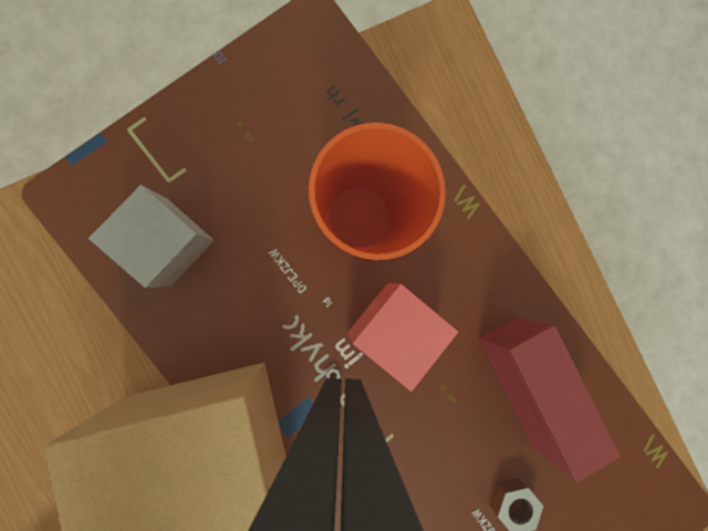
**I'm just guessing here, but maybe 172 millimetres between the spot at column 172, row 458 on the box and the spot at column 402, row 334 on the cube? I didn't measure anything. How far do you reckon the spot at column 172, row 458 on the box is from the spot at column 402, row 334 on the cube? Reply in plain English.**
A string stretched from the spot at column 172, row 458 on the box to the spot at column 402, row 334 on the cube would measure 153 millimetres.

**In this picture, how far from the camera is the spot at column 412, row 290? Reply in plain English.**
The depth of the spot at column 412, row 290 is 328 millimetres.

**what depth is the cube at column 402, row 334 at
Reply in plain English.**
The camera is separated from the cube at column 402, row 334 by 274 millimetres.

